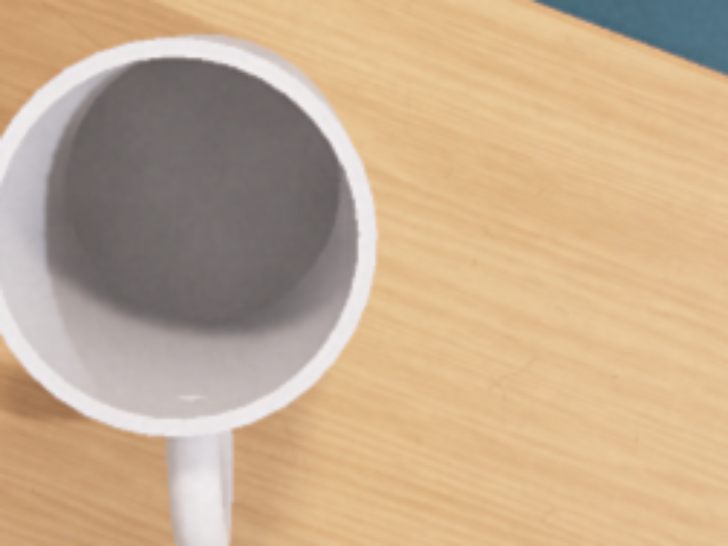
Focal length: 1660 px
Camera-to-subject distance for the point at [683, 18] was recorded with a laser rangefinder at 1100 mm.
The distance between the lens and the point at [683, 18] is 1100 mm.
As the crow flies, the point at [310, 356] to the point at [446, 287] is 89 mm.
